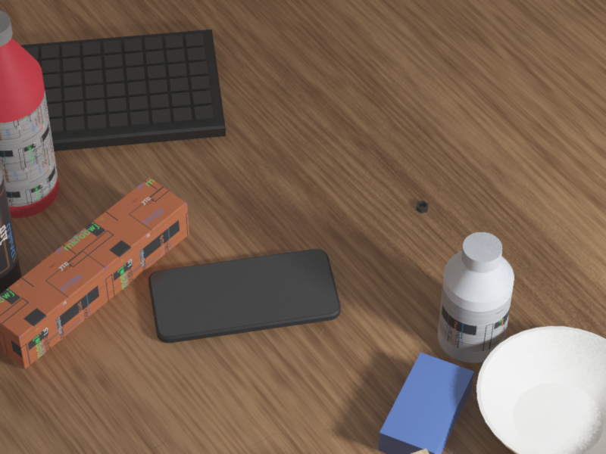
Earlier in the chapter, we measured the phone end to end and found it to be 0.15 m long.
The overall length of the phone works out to 0.15 m.
